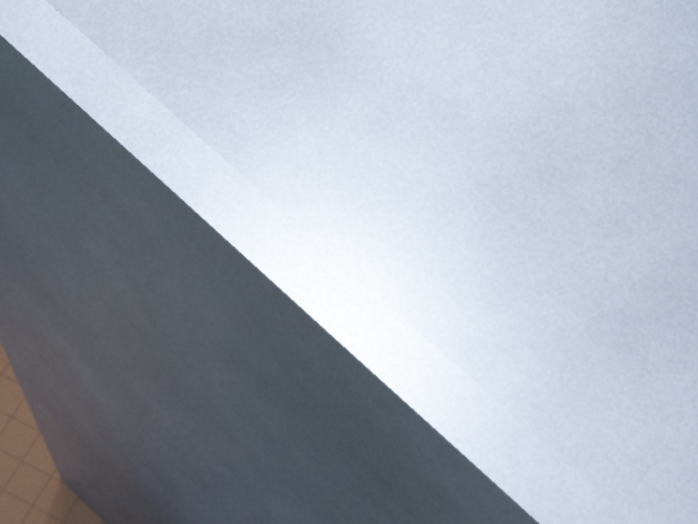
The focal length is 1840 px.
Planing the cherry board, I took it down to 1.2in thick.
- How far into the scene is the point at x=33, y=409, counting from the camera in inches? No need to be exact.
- 24in.
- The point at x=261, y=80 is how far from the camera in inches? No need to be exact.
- 13in.
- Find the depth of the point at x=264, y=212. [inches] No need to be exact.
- 12in.
